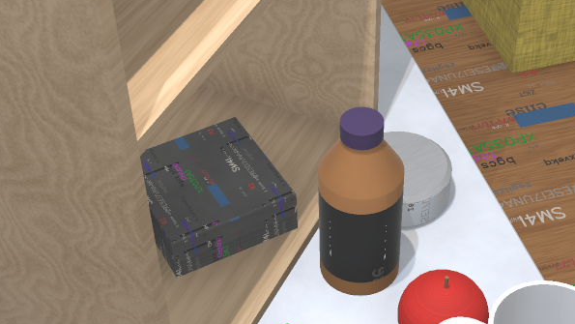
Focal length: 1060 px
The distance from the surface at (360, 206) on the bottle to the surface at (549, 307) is 5.7 inches.
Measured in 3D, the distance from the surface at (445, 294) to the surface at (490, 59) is 55.6 inches.
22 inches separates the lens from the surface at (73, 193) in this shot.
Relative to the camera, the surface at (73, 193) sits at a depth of 22 inches.
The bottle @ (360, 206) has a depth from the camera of 28.1 inches.
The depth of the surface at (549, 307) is 25.6 inches.
